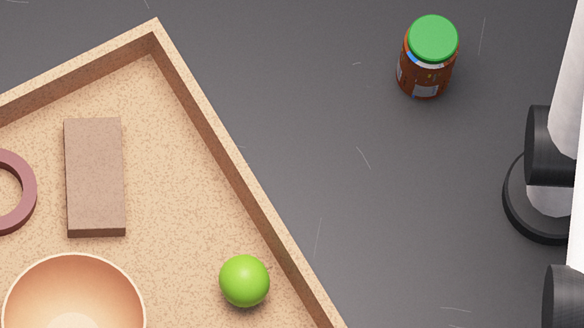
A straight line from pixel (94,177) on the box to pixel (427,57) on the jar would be 44 cm long.
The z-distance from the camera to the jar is 452 cm.
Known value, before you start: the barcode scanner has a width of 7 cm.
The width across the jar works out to 7 cm.
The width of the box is 7 cm.
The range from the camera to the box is 451 cm.
